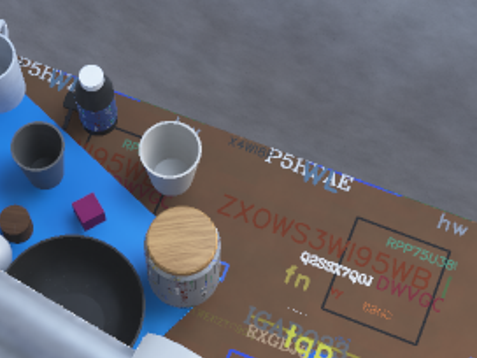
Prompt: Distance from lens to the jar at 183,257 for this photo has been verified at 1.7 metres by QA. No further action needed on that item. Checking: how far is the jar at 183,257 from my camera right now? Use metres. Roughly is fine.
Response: The camera is 1.7 metres from the jar at 183,257.

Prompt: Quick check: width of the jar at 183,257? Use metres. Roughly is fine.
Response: 0.1 metres

